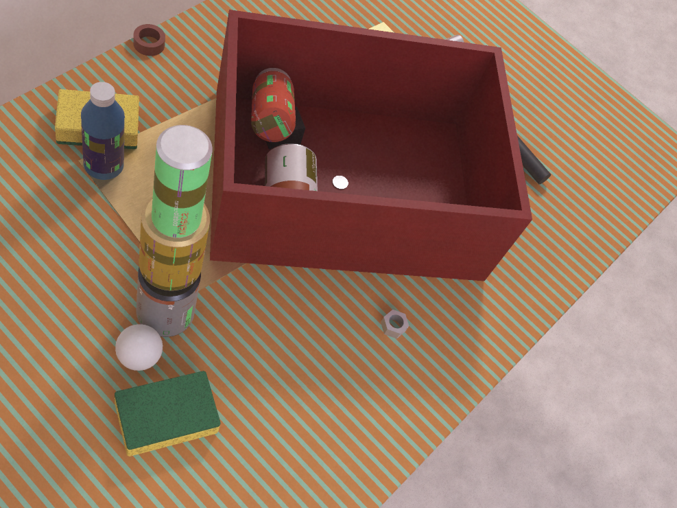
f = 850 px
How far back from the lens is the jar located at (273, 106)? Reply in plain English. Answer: It's about 1141 mm away.
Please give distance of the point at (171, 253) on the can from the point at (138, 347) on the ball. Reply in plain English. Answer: Just about 159 mm.
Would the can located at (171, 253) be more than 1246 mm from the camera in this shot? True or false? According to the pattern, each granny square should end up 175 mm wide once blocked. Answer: false
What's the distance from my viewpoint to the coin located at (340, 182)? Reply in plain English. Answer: 1271 mm.
